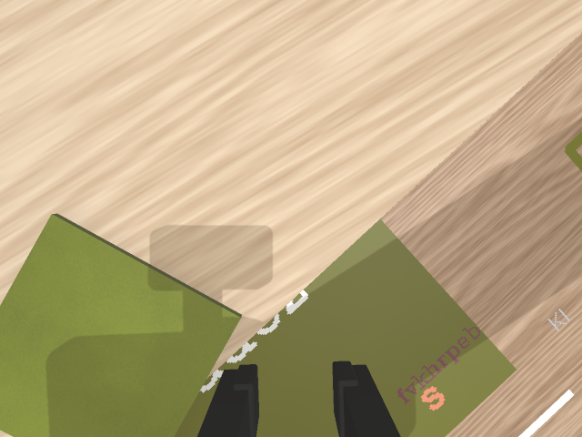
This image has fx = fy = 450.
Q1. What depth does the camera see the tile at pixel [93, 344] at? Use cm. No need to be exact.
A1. Approximately 18 centimeters.

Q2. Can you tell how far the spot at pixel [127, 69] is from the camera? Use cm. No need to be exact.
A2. Approximately 18 centimeters.

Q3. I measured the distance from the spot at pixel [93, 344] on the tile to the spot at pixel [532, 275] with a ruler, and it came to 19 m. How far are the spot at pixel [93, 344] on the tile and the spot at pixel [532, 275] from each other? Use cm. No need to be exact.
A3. About 19 centimeters, going by the photo. Is 19 m a typo?

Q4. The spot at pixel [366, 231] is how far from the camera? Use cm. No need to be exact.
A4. Approximately 19 centimeters.

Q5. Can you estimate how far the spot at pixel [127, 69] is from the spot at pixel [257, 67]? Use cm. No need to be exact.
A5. Approximately 5 centimeters.

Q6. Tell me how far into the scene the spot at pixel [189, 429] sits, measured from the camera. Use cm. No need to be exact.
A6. Approximately 19 centimeters.

